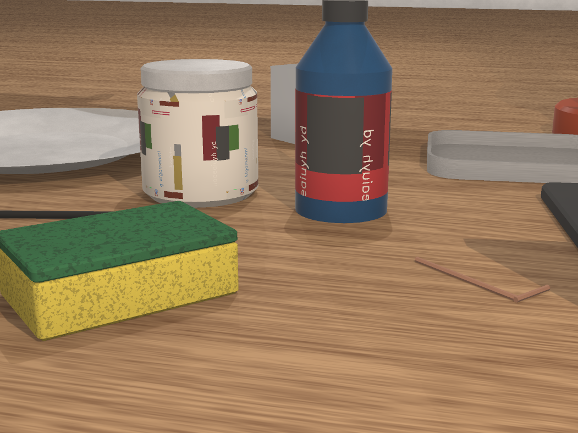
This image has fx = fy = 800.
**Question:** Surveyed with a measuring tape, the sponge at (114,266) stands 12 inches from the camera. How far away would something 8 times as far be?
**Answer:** 96 inches

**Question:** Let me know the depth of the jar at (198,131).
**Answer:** 17.5 inches

